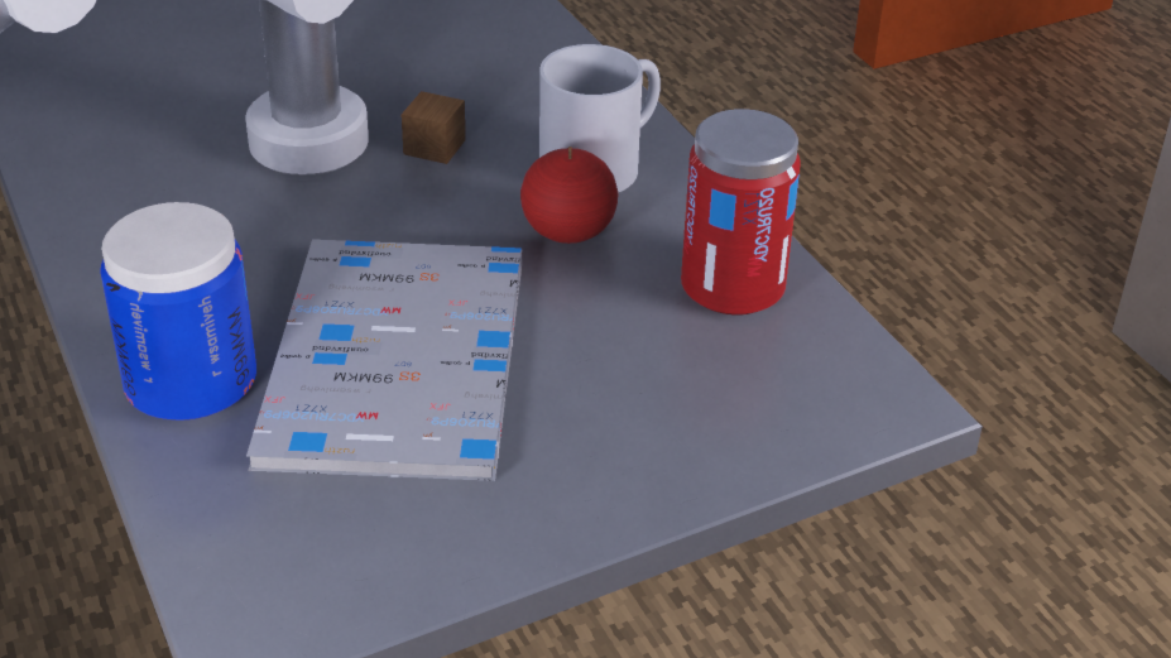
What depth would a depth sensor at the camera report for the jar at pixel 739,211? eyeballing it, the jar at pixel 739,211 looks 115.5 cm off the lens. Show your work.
Real size ~ 7.8 cm
Edge pixels: (686, 207), (794, 216)
Apparent size = sqrt((794 - 686)**2 + (216 - 207)**2) = 108 px
Focal length ~ 1620 px
Distance = focal length * real size / apparent size = 1620 * 7.8 / 108 = 117.0 cm
